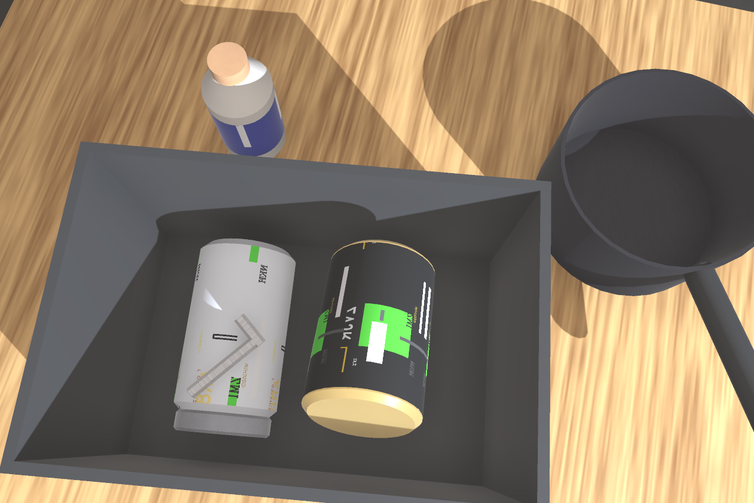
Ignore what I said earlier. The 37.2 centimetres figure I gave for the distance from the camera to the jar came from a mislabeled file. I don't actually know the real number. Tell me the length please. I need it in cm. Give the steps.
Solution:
Depth ≈ 45.4 cm
Edges: (221, 434), (246, 239)
Apparent size = √((246 − 221)² + (434 − 239)²) = 197 px
Focal length ≈ 620 px
Physical size = depth × apparent size / focal length = 45.4 × 197 / 620 = 14.4 cm
